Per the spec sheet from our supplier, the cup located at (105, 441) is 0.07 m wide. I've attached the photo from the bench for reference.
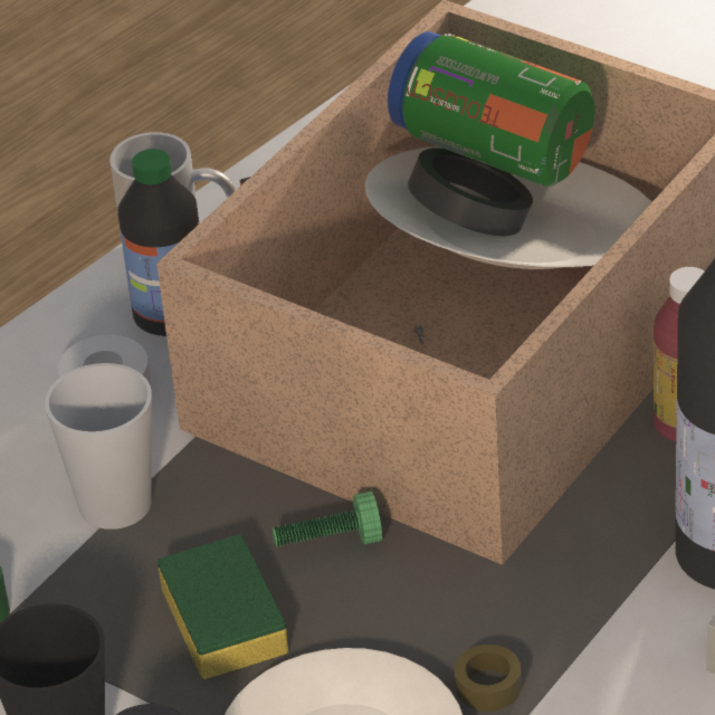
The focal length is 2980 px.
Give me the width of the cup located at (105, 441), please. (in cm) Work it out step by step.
Real size ≈ 7.0 cm (given)
So the width is 7.0 cm.
